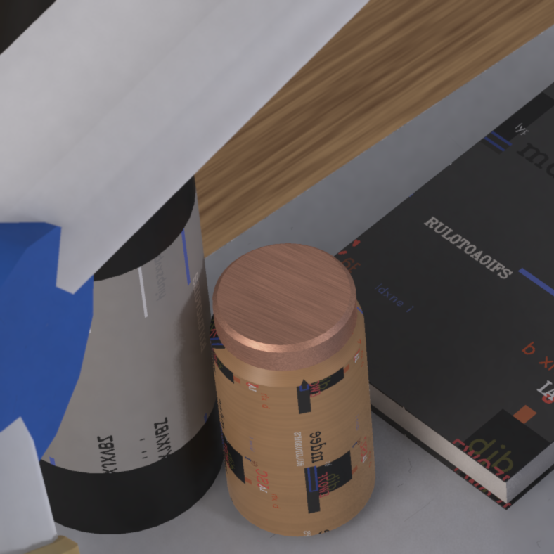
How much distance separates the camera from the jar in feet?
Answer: about 5.2 ft
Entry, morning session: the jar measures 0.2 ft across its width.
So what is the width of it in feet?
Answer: 0.2 ft
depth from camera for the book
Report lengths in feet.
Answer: about 5.8 ft
